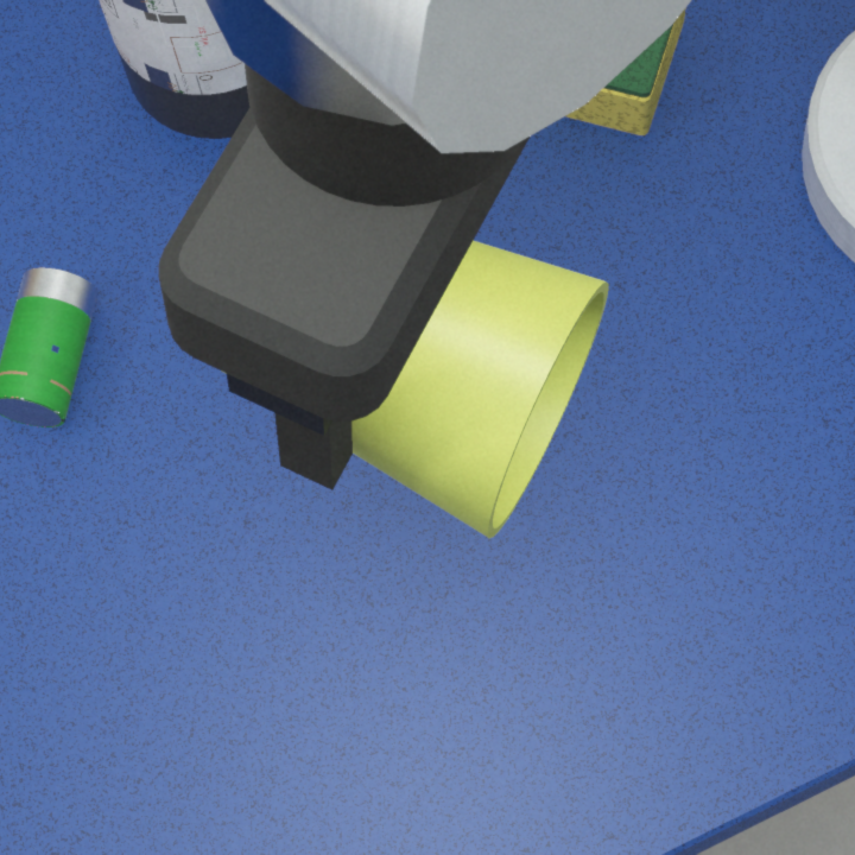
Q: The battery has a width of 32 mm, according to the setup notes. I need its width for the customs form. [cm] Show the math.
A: True size ≈ 3.2 cm (your figure)
Answer: 3.2 cm
